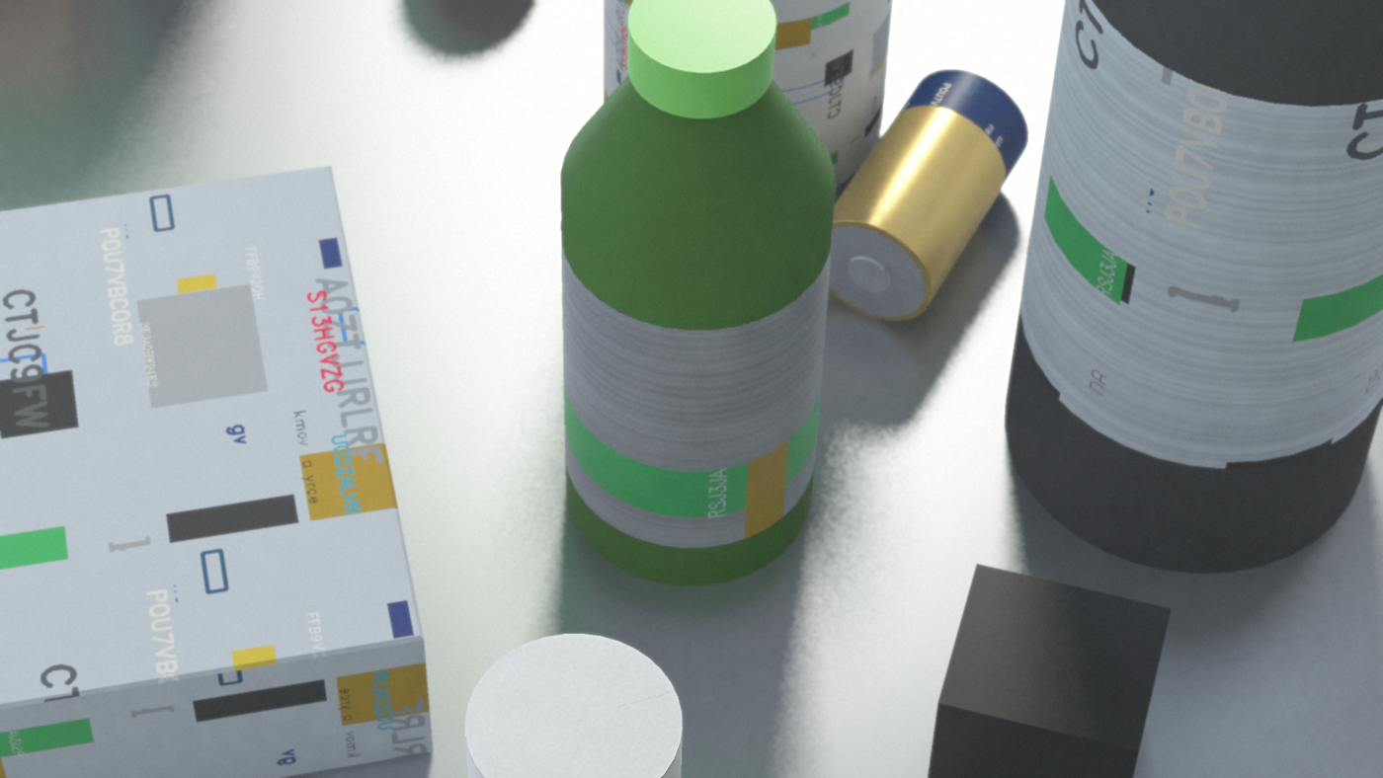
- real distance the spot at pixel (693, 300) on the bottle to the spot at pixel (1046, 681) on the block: 11 cm
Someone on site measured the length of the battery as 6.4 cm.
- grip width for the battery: 3 cm
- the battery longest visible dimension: 6.4 cm
